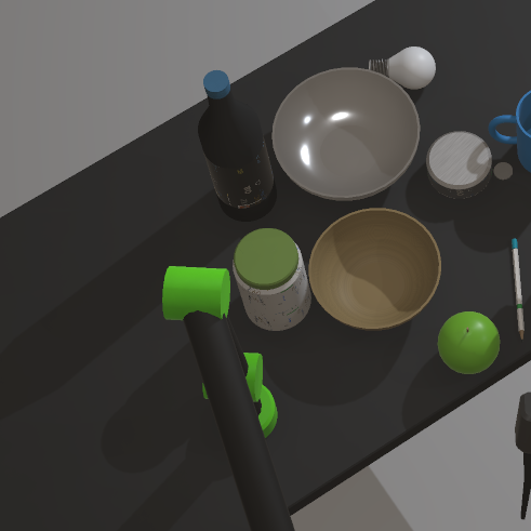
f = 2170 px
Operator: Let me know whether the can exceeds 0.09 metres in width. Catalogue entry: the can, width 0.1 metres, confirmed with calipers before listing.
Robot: yes
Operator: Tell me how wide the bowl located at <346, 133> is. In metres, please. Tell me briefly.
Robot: 0.22 metres
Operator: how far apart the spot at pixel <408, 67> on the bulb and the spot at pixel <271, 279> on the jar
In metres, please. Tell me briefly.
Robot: 0.46 metres
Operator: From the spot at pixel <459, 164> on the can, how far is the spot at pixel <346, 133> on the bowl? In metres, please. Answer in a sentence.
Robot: It comes to 0.2 metres.
